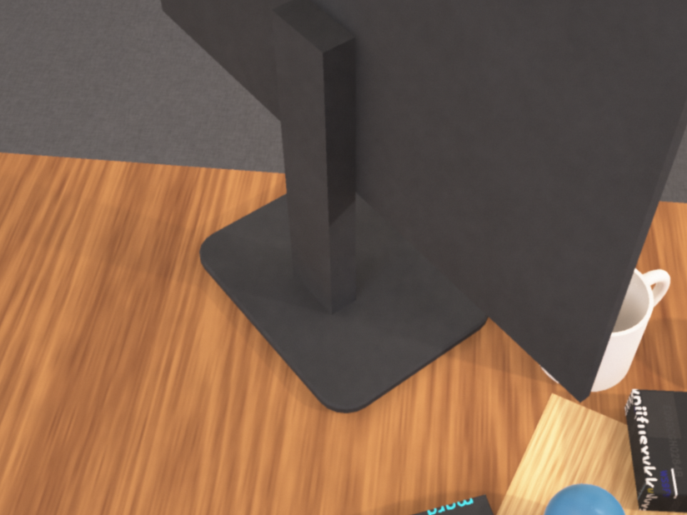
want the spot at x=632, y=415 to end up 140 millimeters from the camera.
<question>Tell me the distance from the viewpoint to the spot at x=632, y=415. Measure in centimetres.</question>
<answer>approx. 71.1 cm</answer>
